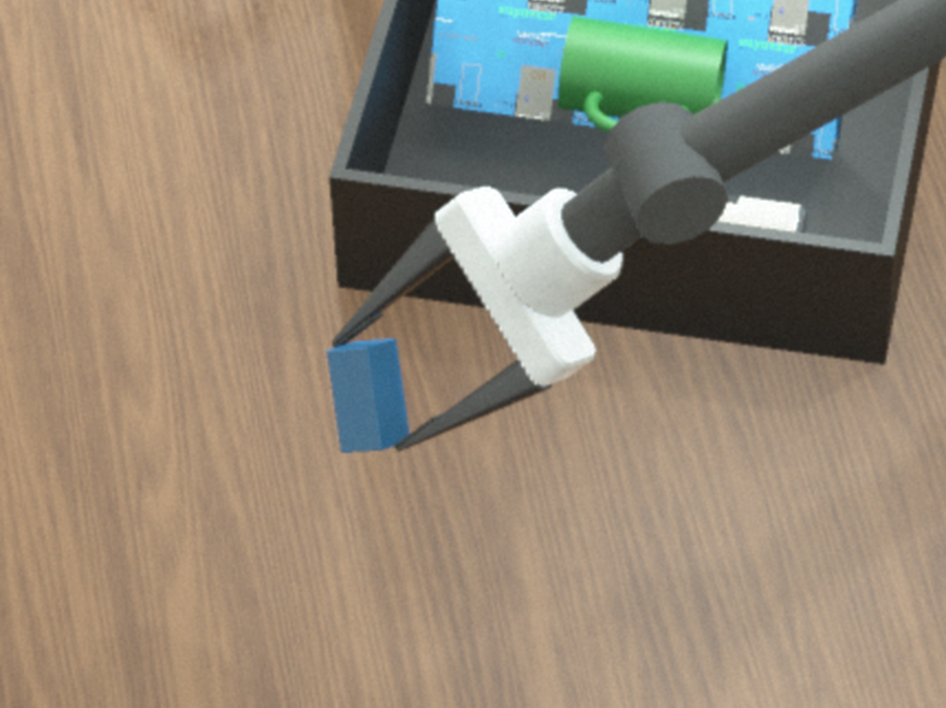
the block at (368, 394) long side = 0.07 metres
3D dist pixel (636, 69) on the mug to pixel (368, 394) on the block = 0.41 metres
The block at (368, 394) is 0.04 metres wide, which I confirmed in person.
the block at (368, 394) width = 0.04 metres
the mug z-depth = 2.77 metres
